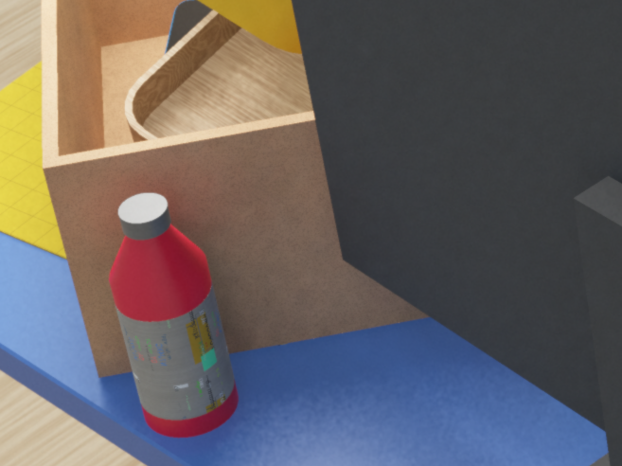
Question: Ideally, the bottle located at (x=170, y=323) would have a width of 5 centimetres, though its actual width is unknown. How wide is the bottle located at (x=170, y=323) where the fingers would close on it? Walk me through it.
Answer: Depth ≈ 178.3 cm
Endpoints: (121, 326), (216, 302)
Size in pixels = √((216 − 121)² + (326 − 302)²) = 98 px
Focal length ≈ 2890 px
True size = depth × size in pixels / focal length = 178.3 × 98 / 2890 = 6.0 cm
